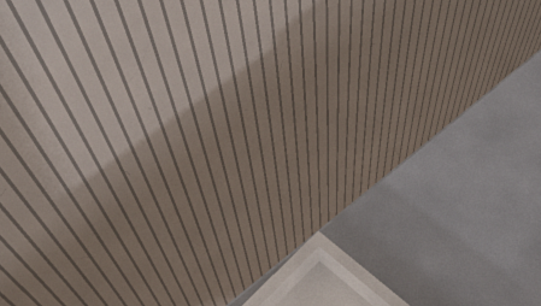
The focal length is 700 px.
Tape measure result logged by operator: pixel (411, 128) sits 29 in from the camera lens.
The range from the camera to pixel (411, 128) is 29 in.
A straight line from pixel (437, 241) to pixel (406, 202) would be 0.8 in long.
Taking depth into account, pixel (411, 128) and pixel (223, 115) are 12.4 in apart.
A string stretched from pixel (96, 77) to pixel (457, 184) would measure 7.6 in.
